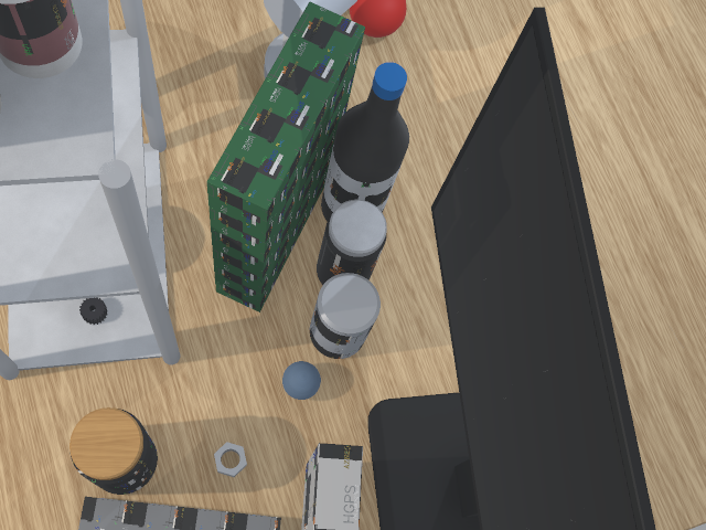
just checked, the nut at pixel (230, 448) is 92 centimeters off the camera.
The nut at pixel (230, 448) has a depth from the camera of 92 centimeters.
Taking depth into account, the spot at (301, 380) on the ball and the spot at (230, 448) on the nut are 10.2 centimeters apart.
